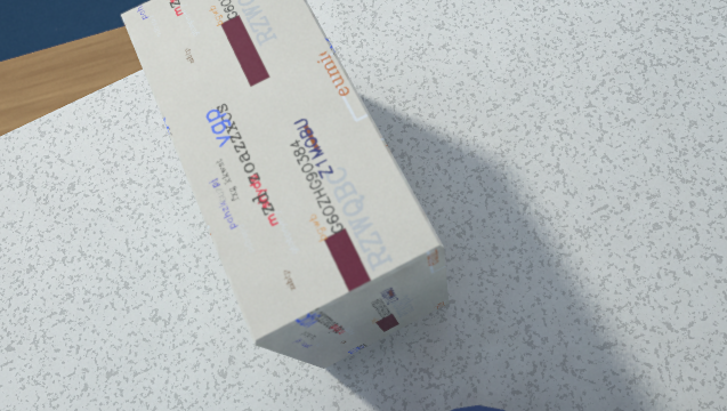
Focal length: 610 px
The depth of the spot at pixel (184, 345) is 232 millimetres.
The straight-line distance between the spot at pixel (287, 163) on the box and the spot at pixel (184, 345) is 107 millimetres.
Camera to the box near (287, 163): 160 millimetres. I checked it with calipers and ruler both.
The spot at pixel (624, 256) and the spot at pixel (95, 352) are 202 millimetres apart.
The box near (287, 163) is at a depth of 160 millimetres.
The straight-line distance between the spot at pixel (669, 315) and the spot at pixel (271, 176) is 148 millimetres.
